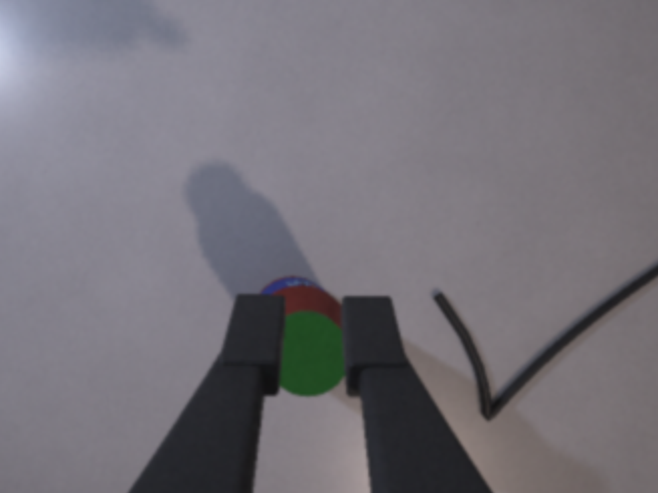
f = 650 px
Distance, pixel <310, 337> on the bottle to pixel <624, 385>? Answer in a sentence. I'd say 247 mm.
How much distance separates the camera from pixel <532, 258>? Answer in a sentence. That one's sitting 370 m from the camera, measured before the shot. About 368 mm, going by the photo. Is 370 m a typo?
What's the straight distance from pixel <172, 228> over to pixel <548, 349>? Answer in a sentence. My estimate is 226 mm.
